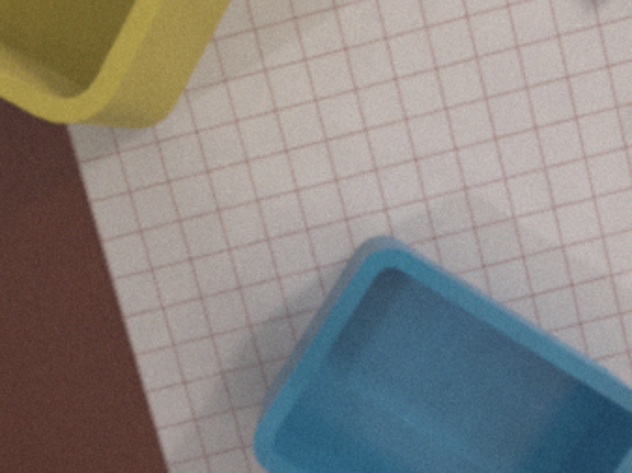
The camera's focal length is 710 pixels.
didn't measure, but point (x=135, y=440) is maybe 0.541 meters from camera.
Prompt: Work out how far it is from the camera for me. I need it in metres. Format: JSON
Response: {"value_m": 0.295}

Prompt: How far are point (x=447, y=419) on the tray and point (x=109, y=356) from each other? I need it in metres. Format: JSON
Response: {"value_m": 0.139}

